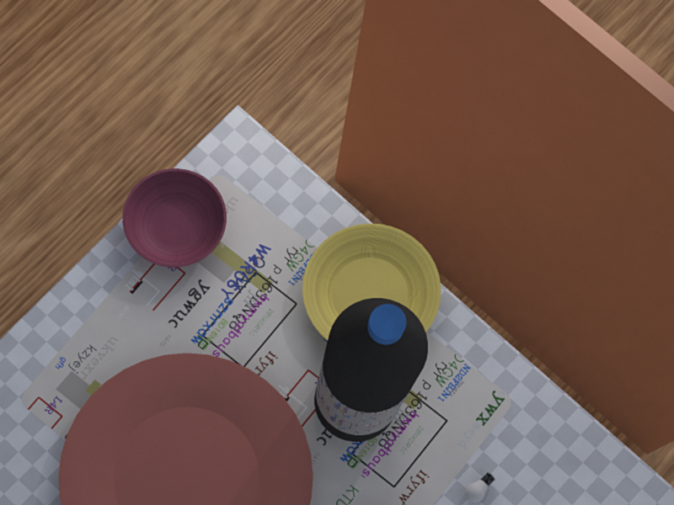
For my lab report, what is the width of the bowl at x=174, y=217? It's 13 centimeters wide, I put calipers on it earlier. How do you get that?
Physical size = 13.0 cm (given)
No estimate is needed, so the answer is 13.0 cm.
